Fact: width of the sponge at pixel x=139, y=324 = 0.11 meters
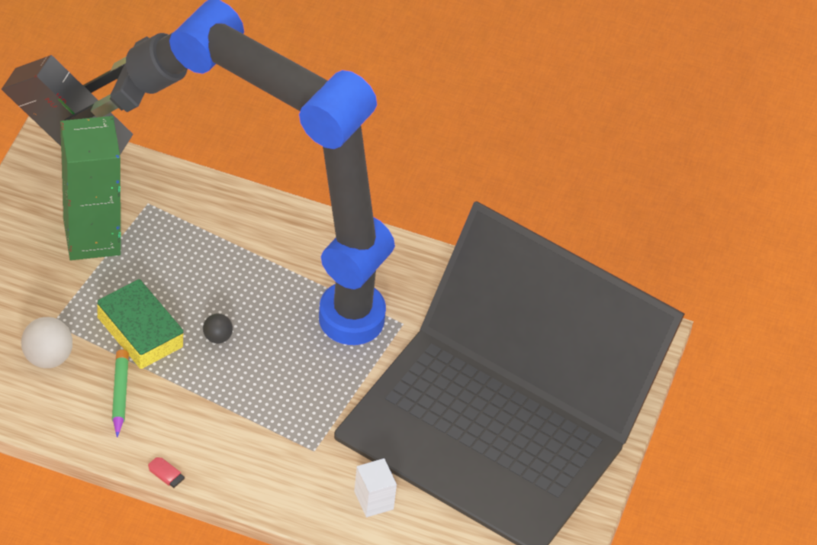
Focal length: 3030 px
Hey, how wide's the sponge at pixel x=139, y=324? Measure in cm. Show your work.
True size: about 11.0 cm (given)
Answer: 11.0 cm
